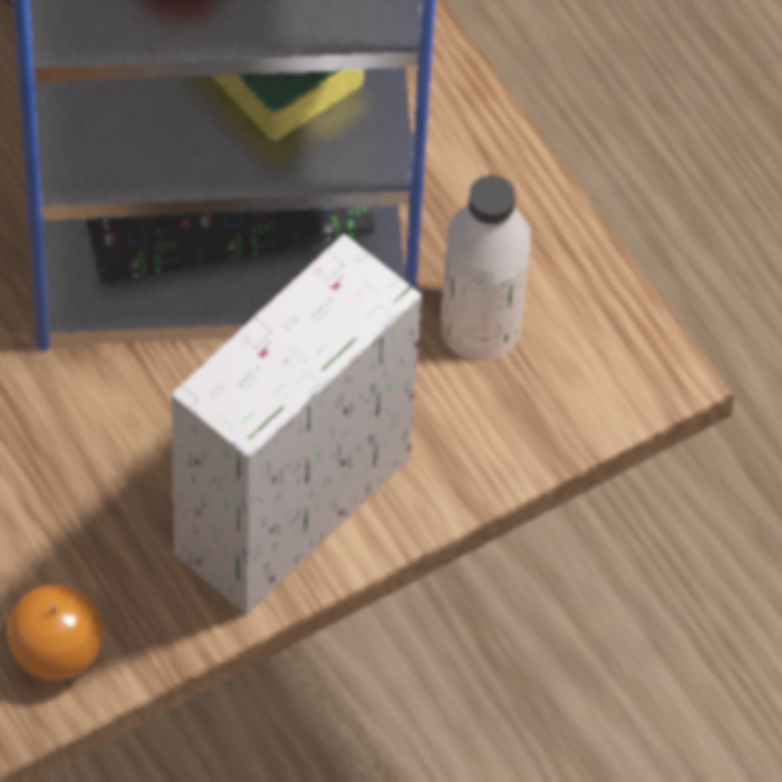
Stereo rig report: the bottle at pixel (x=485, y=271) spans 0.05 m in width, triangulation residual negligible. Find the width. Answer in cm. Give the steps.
True size: about 5.0 cm (your figure)
So the width is 5.0 cm.
